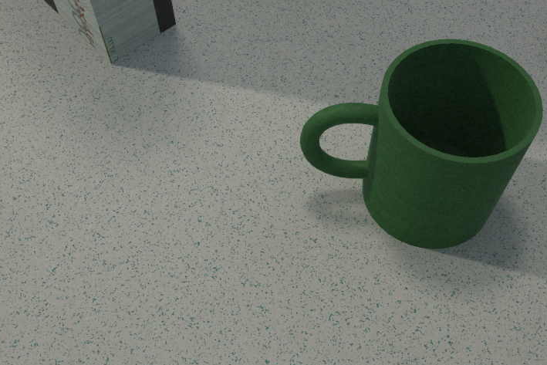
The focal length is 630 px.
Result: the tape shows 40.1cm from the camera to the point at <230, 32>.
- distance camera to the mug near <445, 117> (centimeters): 33.1
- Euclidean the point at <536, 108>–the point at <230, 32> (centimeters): 20.6
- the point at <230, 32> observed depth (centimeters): 40.1
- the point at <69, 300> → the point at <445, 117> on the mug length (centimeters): 21.3
